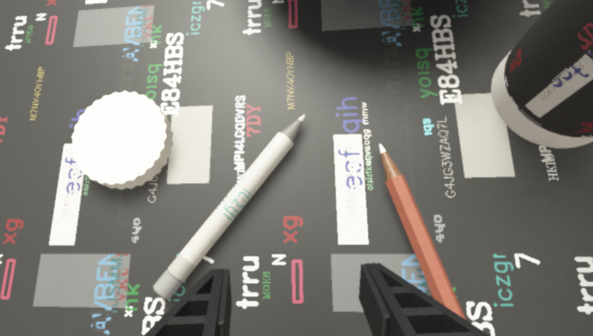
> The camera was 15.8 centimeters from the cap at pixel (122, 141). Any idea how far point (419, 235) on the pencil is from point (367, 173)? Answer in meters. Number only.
0.03
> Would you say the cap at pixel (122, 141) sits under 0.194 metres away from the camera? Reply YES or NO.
YES
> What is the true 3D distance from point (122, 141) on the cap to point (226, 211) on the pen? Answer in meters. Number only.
0.053
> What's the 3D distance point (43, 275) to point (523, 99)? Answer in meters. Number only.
0.194
